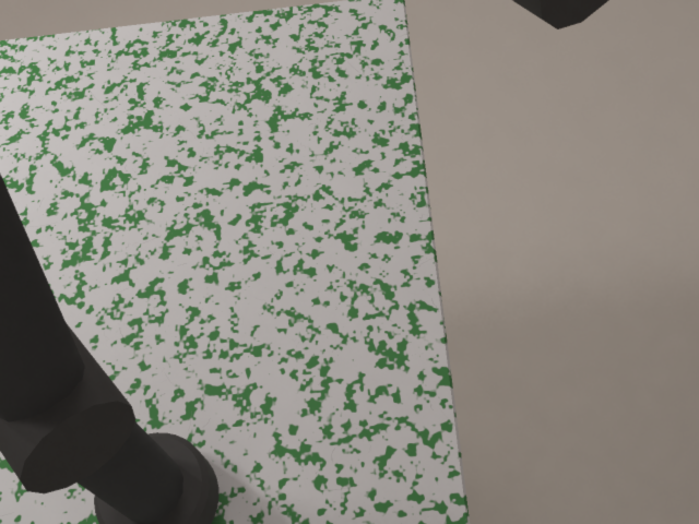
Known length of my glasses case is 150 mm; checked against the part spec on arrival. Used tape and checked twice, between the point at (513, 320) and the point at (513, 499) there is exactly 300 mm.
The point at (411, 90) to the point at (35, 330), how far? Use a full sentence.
A string stretched from the point at (411, 90) to the point at (35, 330) would measure 427 mm.
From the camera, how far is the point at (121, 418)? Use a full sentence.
The range from the camera to the point at (121, 418) is 352 mm.
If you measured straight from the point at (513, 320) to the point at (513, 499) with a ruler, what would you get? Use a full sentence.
A string stretched from the point at (513, 320) to the point at (513, 499) would measure 300 mm.
